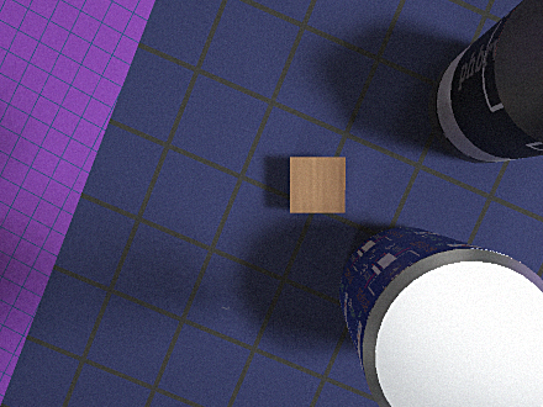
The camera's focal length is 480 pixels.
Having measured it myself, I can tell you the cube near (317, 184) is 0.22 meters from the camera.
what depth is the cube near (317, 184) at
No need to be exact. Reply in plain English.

The depth of the cube near (317, 184) is 0.22 meters.

